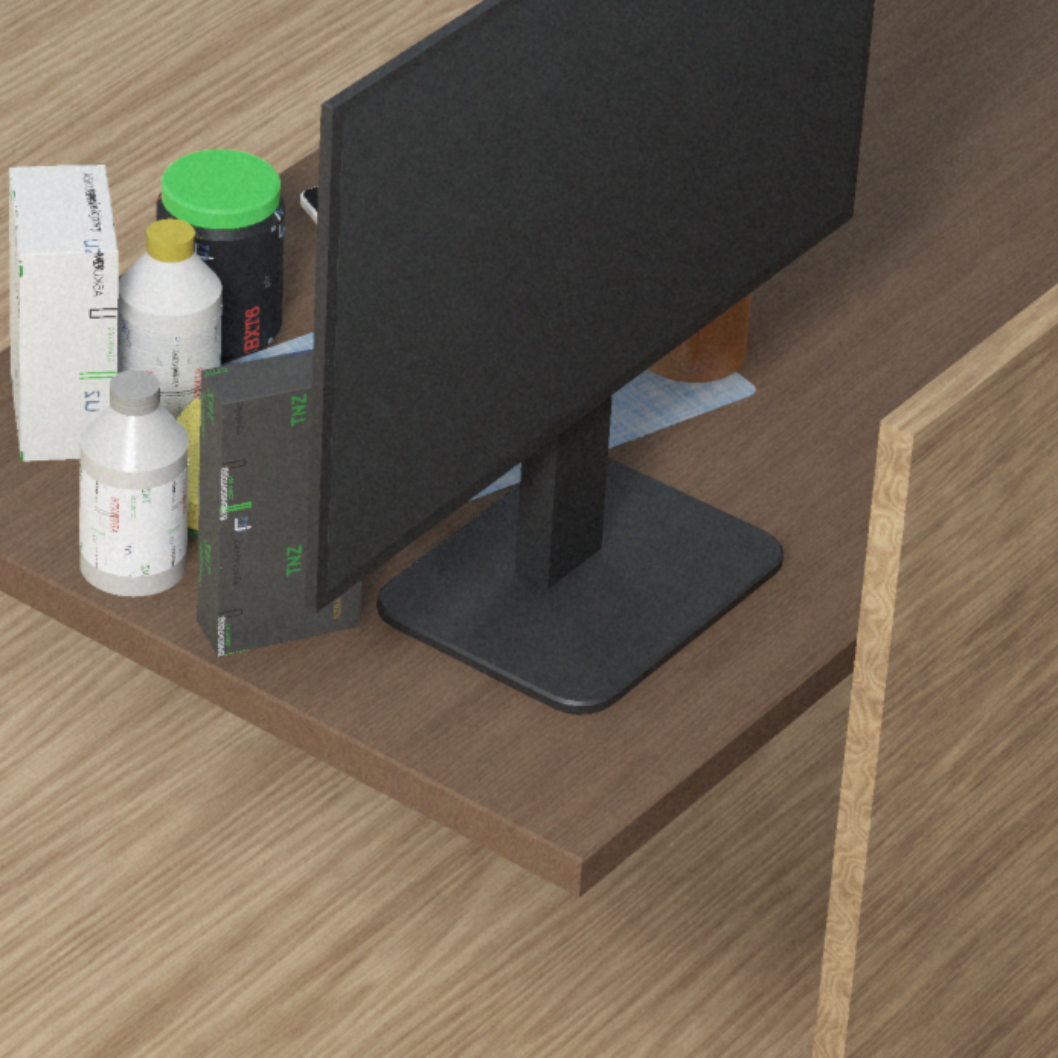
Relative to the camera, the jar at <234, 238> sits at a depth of 11ft.
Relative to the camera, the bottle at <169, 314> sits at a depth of 10.8ft.
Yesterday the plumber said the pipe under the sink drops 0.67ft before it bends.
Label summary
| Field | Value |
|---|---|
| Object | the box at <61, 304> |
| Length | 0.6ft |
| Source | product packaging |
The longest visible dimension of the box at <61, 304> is 0.6ft.
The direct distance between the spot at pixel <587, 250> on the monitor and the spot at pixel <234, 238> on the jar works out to 1.2ft.
